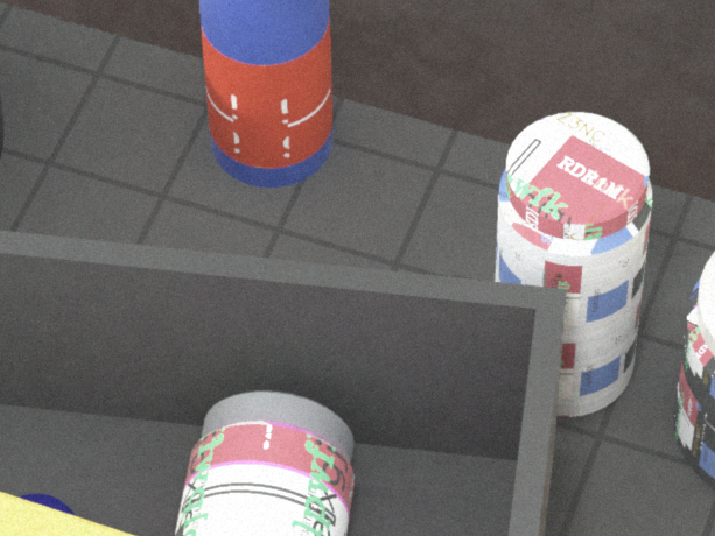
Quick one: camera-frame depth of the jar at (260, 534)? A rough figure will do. 1.2 m.
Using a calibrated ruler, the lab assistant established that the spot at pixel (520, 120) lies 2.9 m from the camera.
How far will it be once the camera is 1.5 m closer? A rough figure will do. 1.4 m.
